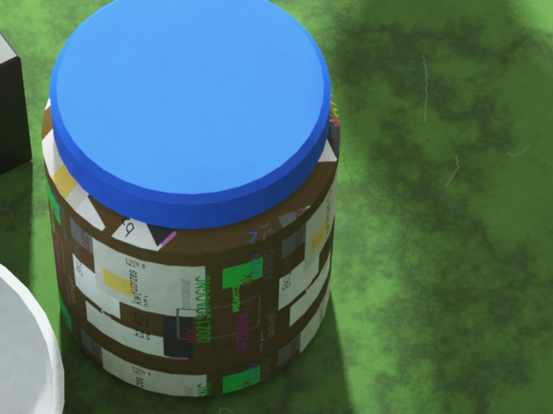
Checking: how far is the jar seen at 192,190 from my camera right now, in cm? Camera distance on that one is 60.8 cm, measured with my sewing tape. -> 60.8
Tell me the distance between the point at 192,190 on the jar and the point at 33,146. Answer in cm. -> 14.9
